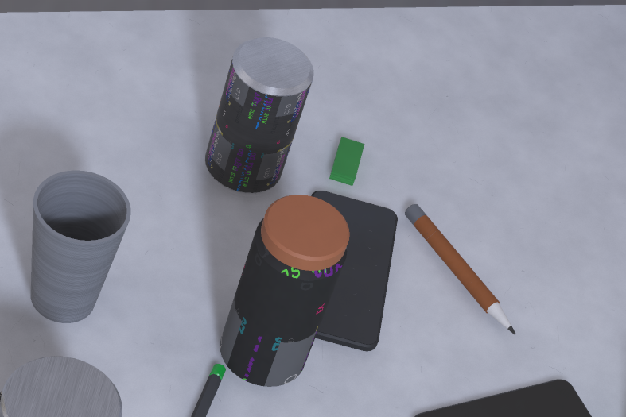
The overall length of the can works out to 13 cm.
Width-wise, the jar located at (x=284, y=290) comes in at 7 cm.
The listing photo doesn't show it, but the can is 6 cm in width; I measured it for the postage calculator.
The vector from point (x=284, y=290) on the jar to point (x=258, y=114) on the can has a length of 19 cm.
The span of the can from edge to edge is 6 cm.
